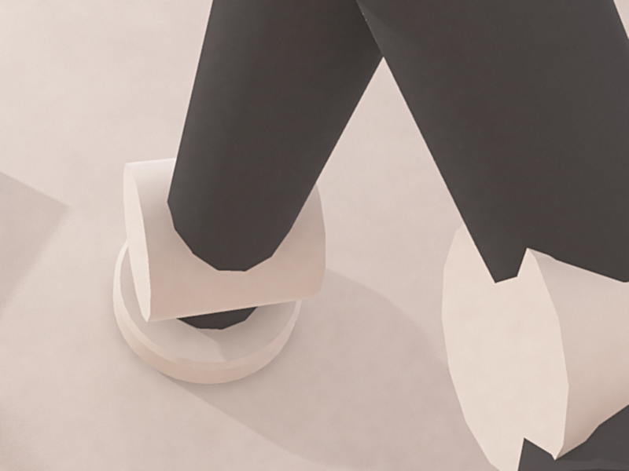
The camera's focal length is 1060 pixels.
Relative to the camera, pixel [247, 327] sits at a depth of 0.76 meters.
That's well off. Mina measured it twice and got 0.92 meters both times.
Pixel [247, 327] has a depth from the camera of 0.92 meters.
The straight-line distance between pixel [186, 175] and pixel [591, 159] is 0.34 meters.
